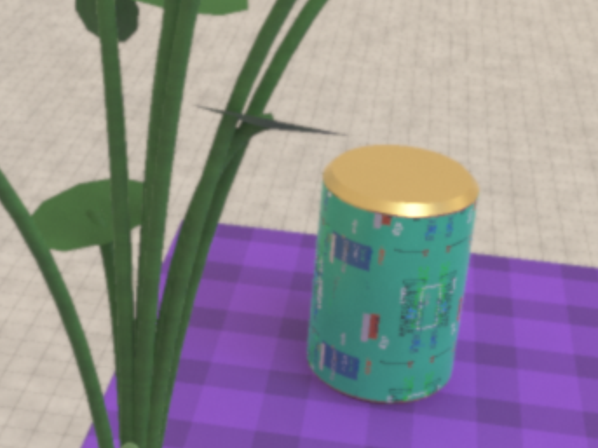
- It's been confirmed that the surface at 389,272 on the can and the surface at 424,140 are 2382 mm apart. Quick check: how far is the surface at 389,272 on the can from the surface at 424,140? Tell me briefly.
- Straight line: 2382 mm.
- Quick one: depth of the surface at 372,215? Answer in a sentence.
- The depth is 519 mm.
